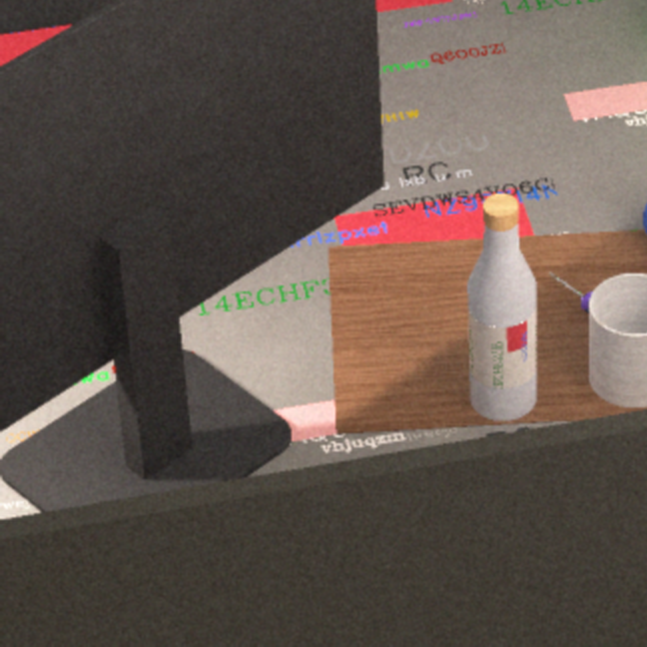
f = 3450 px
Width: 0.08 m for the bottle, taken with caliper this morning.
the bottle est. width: 0.08 m
